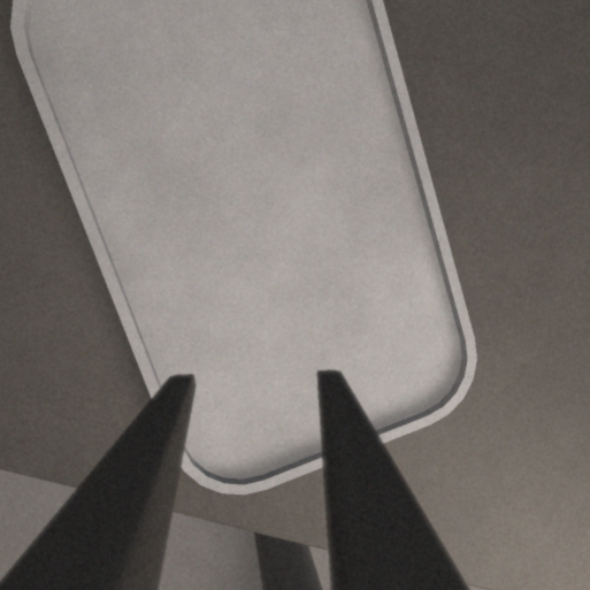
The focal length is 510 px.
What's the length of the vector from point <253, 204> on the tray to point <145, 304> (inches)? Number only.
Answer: 3.1
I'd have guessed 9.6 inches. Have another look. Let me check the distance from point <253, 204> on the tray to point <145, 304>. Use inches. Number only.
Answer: 3.1
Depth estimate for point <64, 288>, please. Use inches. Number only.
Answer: 10.6
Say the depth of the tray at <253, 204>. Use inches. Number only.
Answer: 10.9
